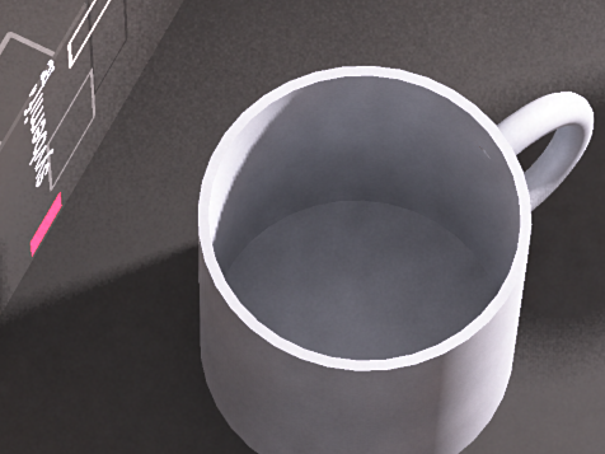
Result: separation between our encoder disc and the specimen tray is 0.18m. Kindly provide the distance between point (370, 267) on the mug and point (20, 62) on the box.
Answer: 0.14m
